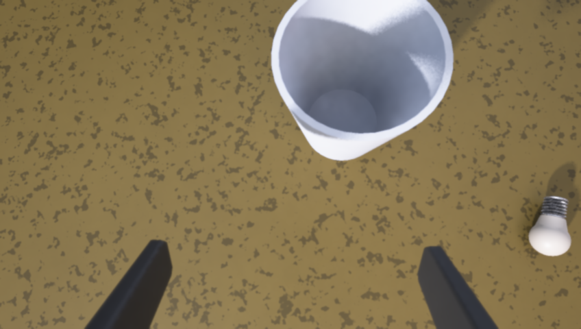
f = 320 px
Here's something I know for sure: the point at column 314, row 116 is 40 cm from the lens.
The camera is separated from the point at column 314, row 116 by 40 cm.
